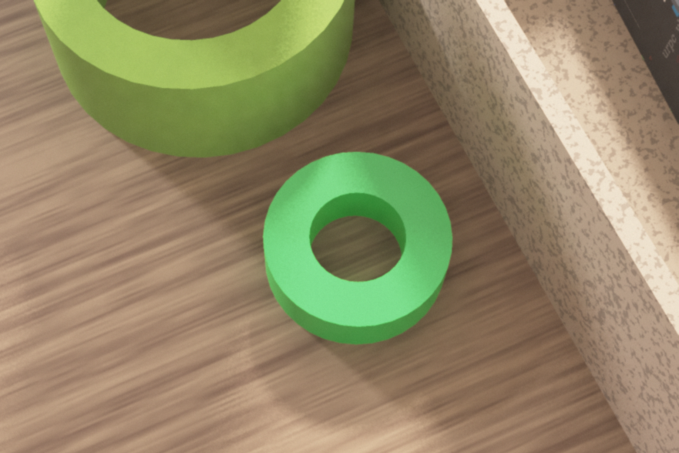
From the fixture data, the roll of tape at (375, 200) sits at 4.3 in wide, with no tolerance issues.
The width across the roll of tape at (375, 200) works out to 4.3 in.
